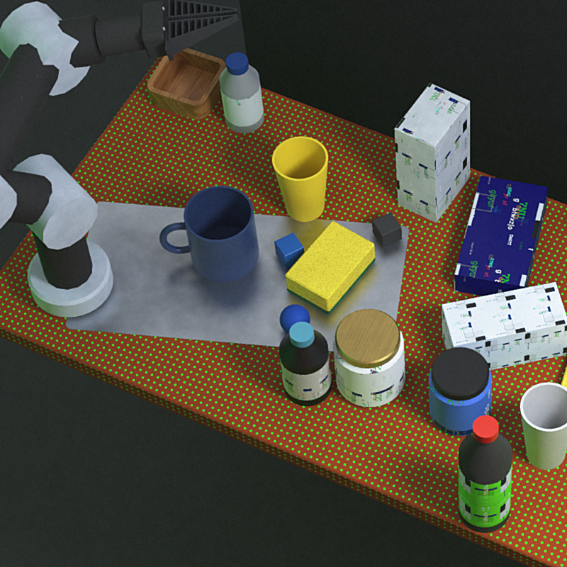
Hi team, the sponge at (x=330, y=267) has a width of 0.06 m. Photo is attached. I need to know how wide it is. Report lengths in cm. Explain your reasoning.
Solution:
True size ≈ 6.0 cm (given)
Answer: 6.0 cm
